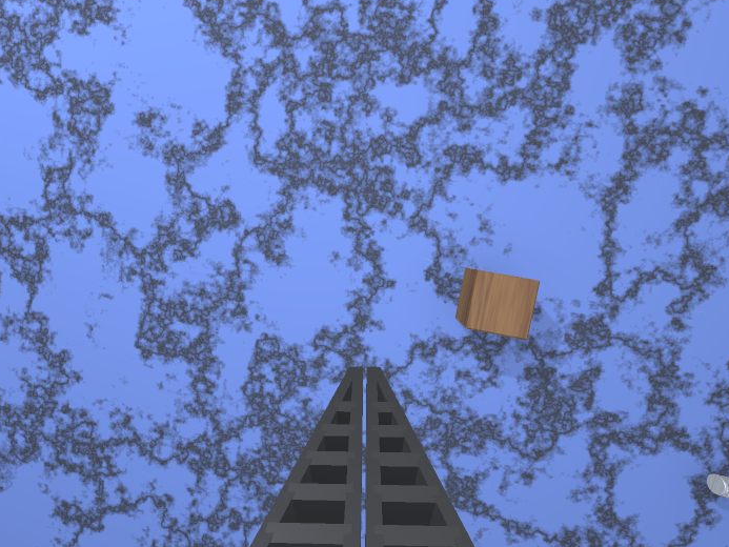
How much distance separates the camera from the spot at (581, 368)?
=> 219 millimetres.
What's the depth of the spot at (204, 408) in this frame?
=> 242 millimetres.
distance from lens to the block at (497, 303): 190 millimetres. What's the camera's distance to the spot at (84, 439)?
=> 255 millimetres.
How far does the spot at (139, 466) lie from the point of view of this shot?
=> 253 millimetres.
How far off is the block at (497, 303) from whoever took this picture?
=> 190 millimetres.
